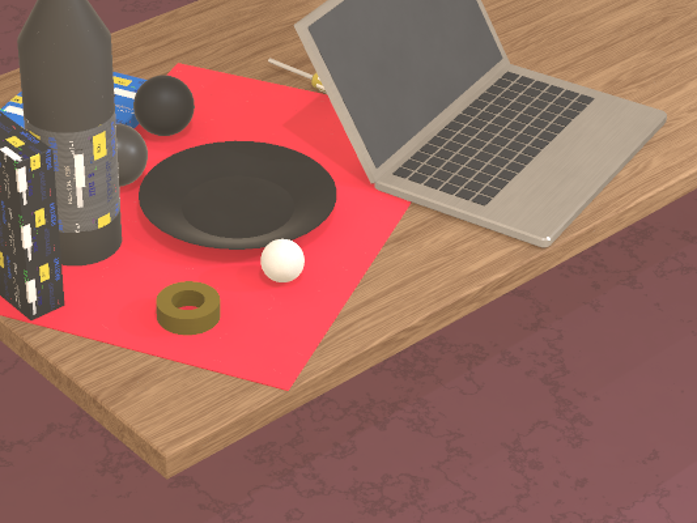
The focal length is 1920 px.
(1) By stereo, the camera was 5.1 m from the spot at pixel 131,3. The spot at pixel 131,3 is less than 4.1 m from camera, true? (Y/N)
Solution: N
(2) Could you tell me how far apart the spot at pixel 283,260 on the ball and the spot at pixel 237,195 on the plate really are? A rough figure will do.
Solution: It comes to 0.2 m.
